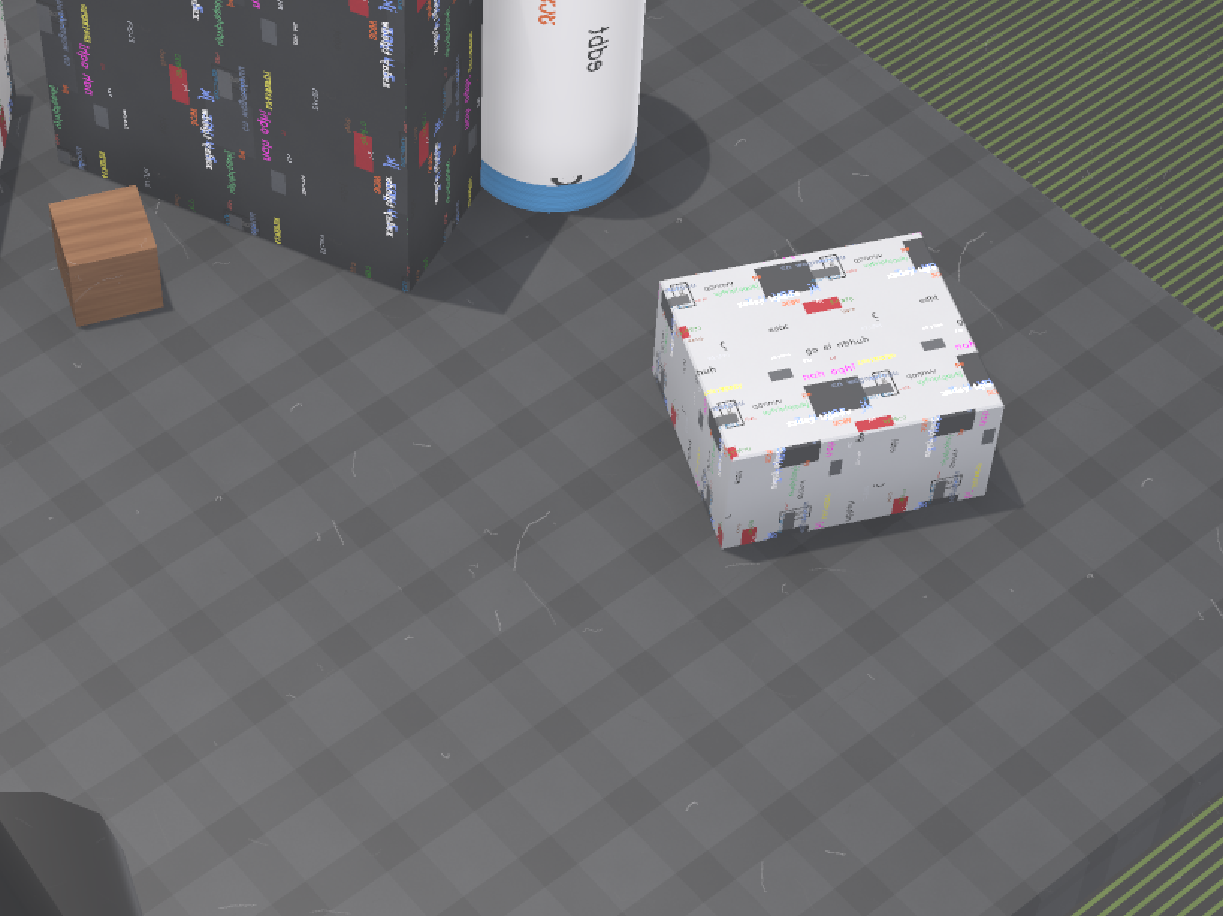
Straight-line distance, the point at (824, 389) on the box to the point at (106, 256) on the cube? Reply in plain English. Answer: About 0.268 m, straight-line.
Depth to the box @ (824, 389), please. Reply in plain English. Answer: Roughly 1.046 m.
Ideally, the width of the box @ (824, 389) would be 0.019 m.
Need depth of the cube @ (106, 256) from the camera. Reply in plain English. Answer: I'd say 1.106 m.
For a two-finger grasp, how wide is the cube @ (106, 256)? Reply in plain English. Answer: Around 0.035 m across.
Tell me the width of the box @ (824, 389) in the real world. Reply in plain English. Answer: Around 0.112 m across.
